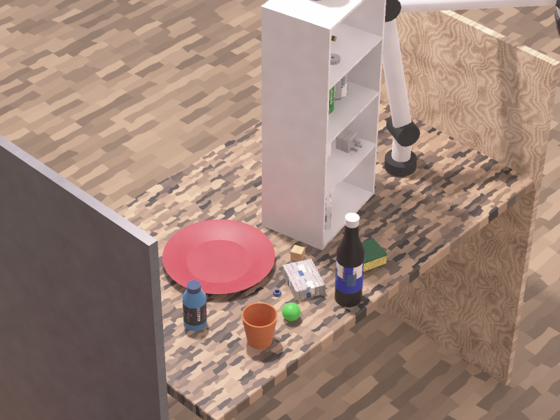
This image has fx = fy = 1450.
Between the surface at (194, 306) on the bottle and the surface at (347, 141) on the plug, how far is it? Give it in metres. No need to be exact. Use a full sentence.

The distance from the surface at (347, 141) on the plug to the surface at (194, 306) on the bottle is 0.6 m.

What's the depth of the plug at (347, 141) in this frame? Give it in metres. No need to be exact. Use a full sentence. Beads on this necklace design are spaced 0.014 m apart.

The distance between the lens and the plug at (347, 141) is 3.3 m.

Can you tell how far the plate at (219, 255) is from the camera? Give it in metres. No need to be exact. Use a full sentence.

Relative to the camera, the plate at (219, 255) sits at a depth of 3.3 m.

